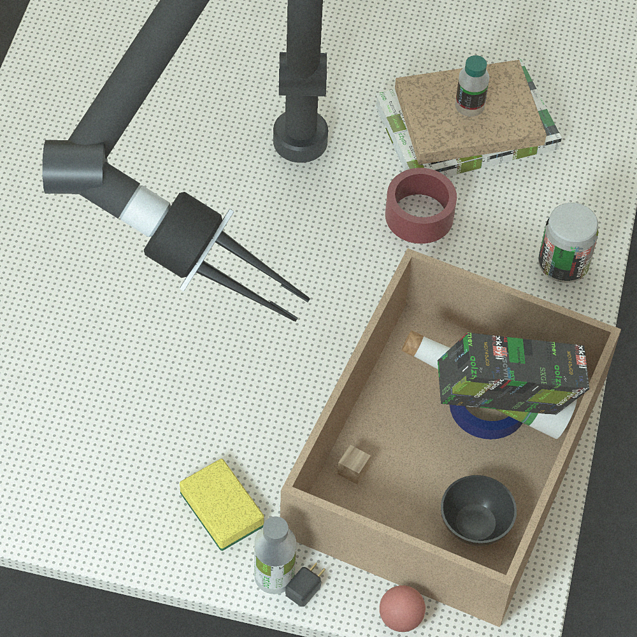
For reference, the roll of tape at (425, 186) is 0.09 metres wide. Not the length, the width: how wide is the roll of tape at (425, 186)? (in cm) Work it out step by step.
Real span ≈ 9.0 cm (as stated)
So the width is 9.0 cm.
